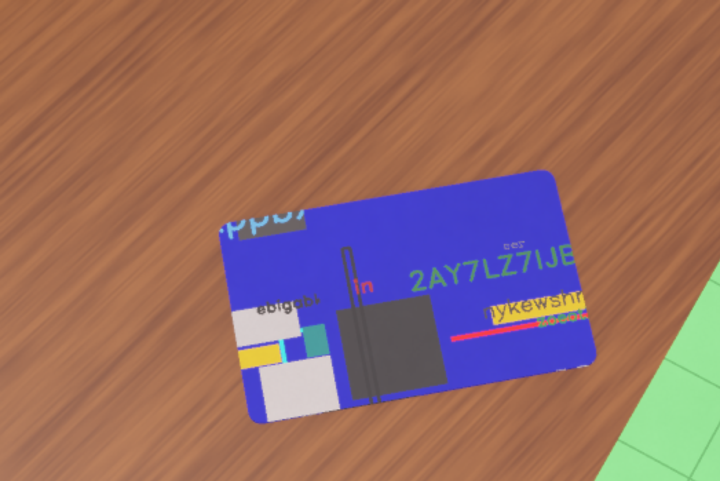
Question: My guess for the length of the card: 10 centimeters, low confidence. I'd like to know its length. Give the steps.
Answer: Distance from the camera ≈ 45.9 cm
Edges: (234, 325), (574, 267)
Apparent span = √((574 − 234)² + (325 − 267)²) = 345 px
Focal length ≈ 1860 px
Real span = distance from the camera × apparent span ÷ focal length = 45.9 × 345 ÷ 1860 = 8.5 cm
